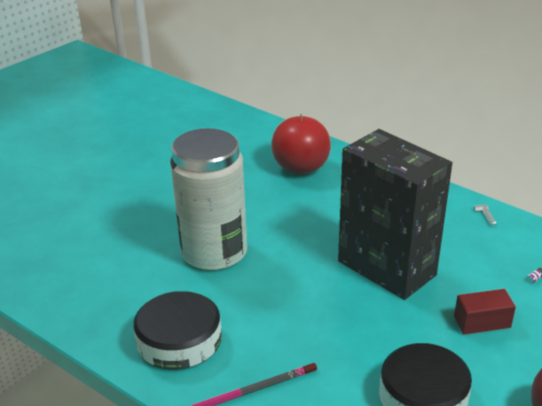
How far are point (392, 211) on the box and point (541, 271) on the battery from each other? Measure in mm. 206 mm
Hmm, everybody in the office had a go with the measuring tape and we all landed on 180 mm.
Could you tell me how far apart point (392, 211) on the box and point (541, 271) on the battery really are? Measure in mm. 180 mm
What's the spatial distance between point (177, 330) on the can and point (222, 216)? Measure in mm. 124 mm
